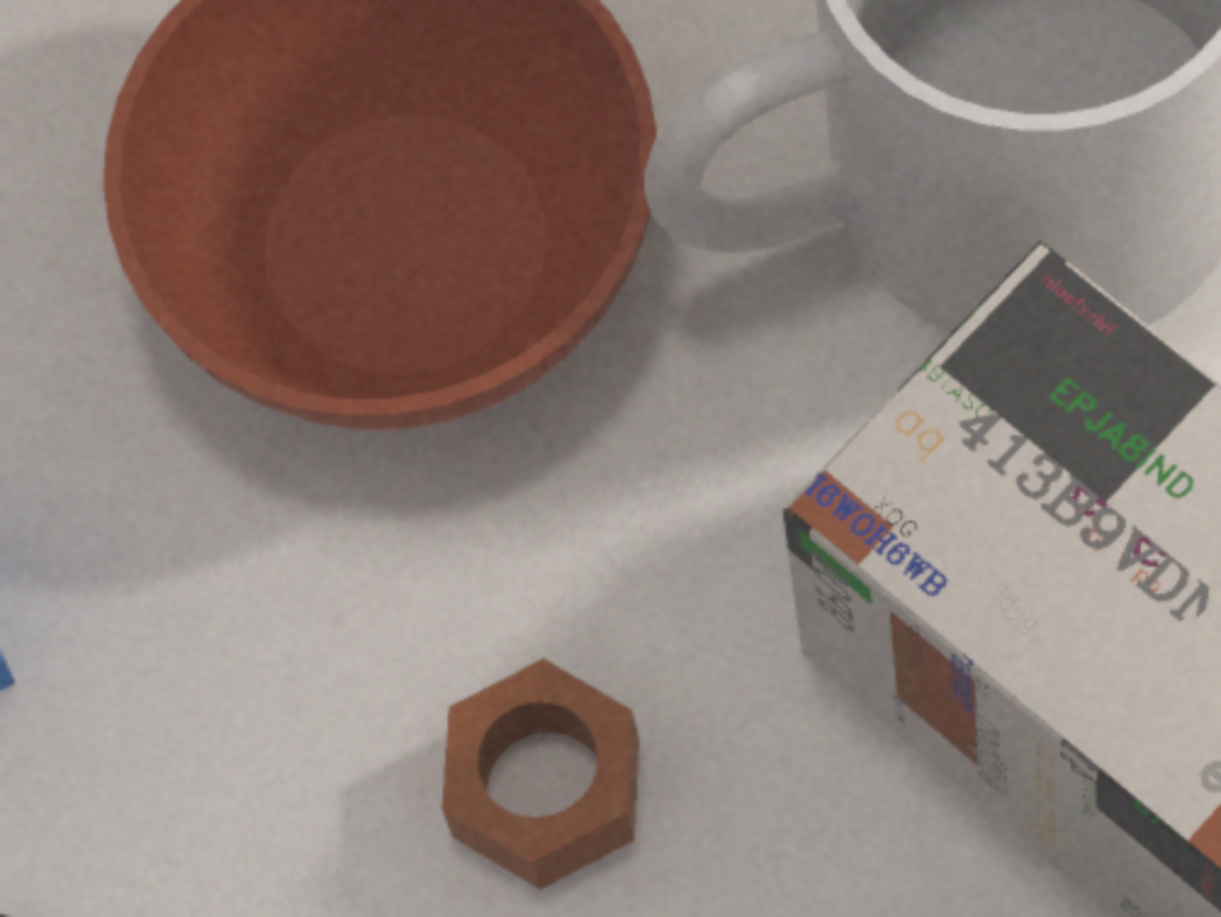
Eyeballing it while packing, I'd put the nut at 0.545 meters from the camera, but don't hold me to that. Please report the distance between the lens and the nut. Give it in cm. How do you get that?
Physical size: about 3.6 cm
Edge pixels: (448, 822), (636, 725)
Size in pixels = sqrt((636 - 448)^2 + (822 - 725)^2) = 212 px
Focal length: about 4890 px
Distance from the camera = focal length * physical size / size in pixels = 4890 * 3.6 / 212 = 83.0 cm
